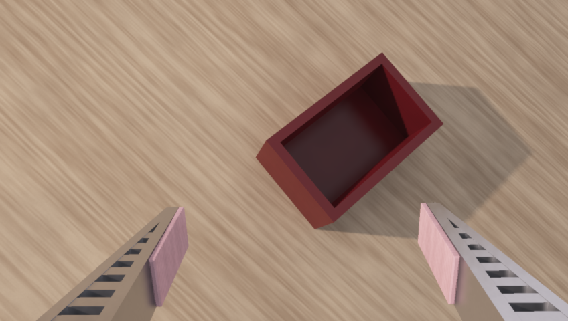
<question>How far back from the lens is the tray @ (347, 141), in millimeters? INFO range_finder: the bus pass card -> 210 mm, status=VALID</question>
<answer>348 millimetres</answer>
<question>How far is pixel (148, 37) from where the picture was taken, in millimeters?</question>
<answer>337 millimetres</answer>
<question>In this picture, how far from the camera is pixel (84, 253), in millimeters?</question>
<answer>291 millimetres</answer>
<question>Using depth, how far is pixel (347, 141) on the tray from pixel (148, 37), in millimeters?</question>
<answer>171 millimetres</answer>
